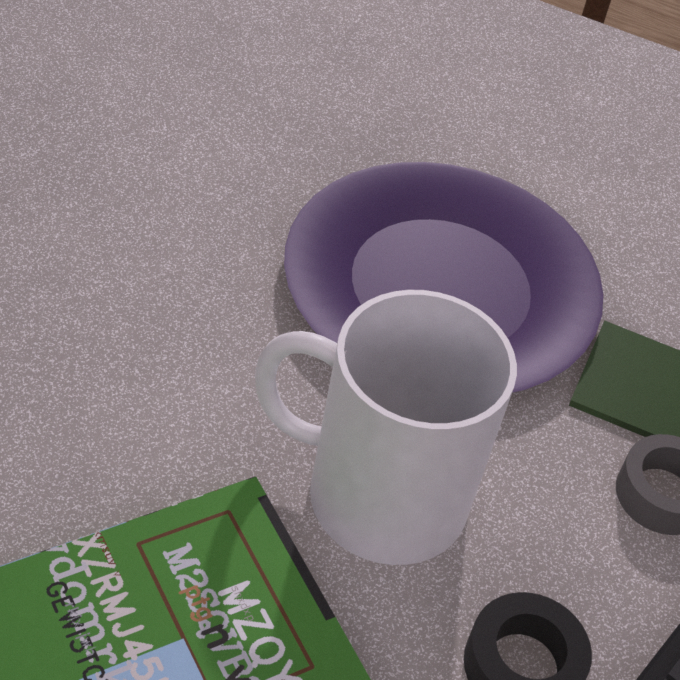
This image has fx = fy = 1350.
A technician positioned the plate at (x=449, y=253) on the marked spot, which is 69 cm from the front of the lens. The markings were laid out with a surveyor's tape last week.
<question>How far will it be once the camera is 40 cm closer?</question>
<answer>29 cm</answer>
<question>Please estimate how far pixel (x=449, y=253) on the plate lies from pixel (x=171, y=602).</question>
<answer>~25 cm</answer>
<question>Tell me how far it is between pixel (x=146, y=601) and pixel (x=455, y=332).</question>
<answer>~16 cm</answer>
